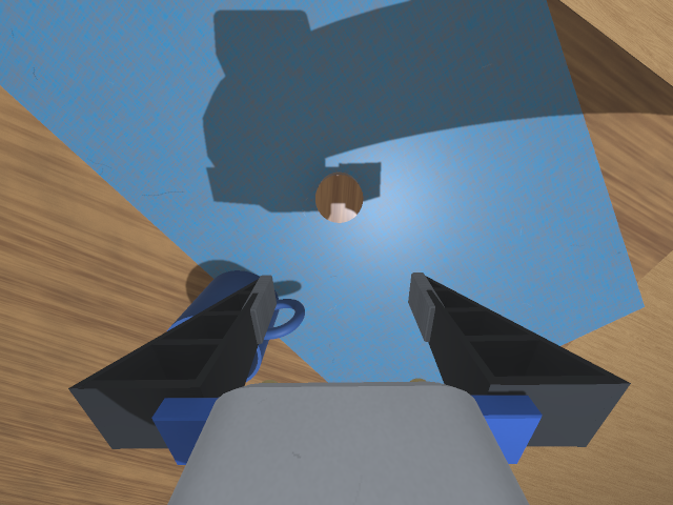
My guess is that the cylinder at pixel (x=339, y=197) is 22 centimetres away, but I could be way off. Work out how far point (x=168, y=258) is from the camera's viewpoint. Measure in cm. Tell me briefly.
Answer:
Looks like 26.3 cm.
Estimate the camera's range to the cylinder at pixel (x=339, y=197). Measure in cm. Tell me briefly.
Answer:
Somewhere near 21.5 cm.
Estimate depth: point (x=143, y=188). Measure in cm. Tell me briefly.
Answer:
Somewhere near 23.3 cm.
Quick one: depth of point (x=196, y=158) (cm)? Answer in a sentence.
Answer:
I'd estimate 22.3 cm.
